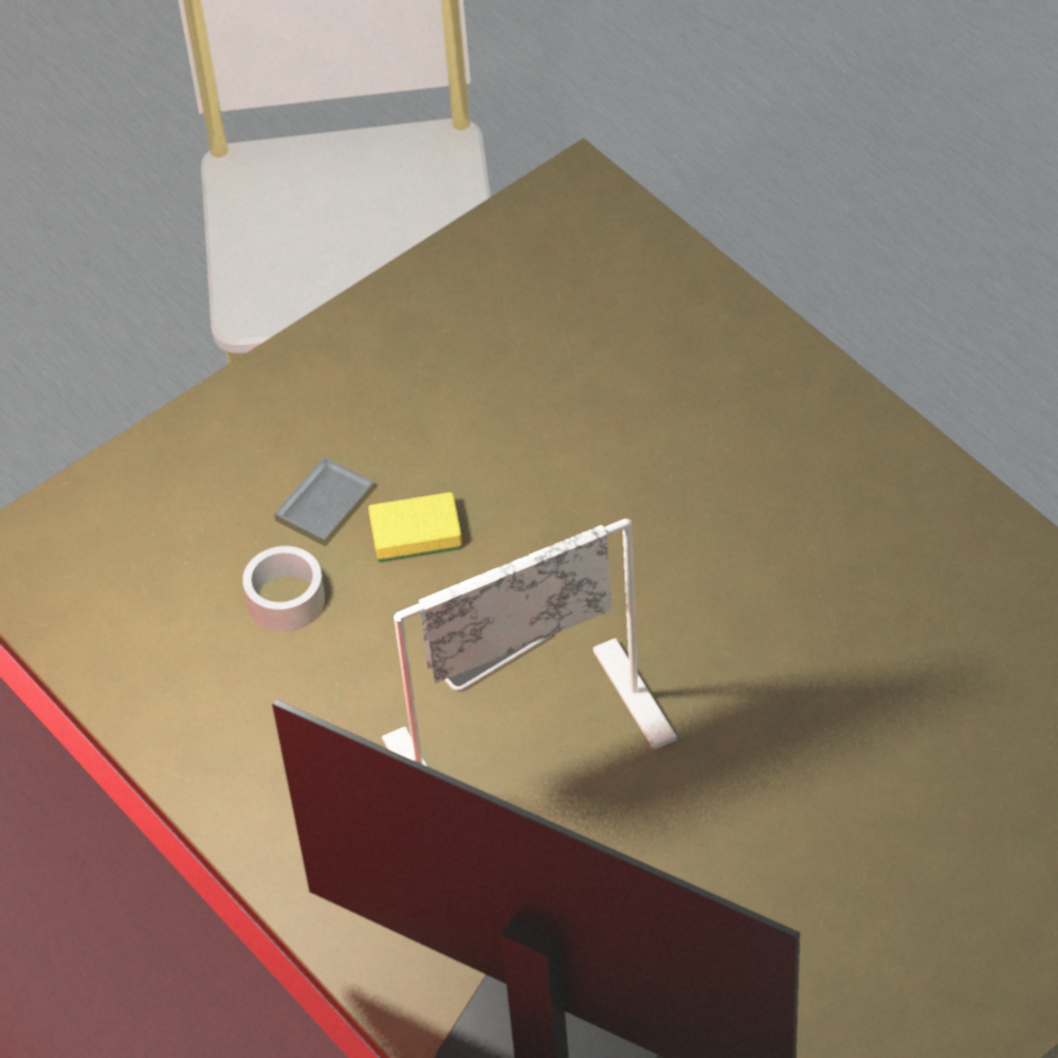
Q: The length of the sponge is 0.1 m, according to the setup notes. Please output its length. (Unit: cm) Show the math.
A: Real span ≈ 10.0 cm (as stated)
Answer: 10.0 cm
